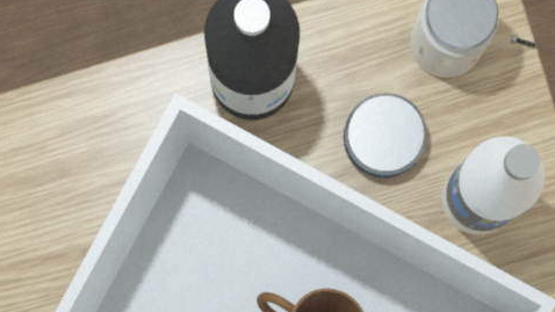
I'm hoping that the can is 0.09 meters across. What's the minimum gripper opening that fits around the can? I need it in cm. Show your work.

Depth ≈ 176.8 cm
Opposite edges: (354, 165), (413, 106)
Apparent span = sqrt((413 - 354)^2 + (165 - 106)^2) = 83 px
Focal length ≈ 1720 px
Real span = depth * apparent span / focal length = 176.8 * 83 / 1720 = 8.5 cm
